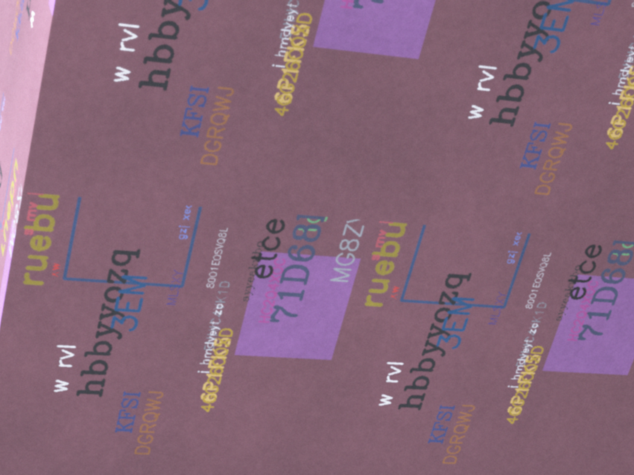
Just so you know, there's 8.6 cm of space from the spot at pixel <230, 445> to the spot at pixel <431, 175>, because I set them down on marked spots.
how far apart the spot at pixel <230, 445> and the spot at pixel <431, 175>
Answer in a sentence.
Between the spot at pixel <230, 445> and the spot at pixel <431, 175>, the distance is 8.6 cm.
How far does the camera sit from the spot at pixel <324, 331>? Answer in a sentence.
The spot at pixel <324, 331> has a depth from the camera of 40.1 cm.
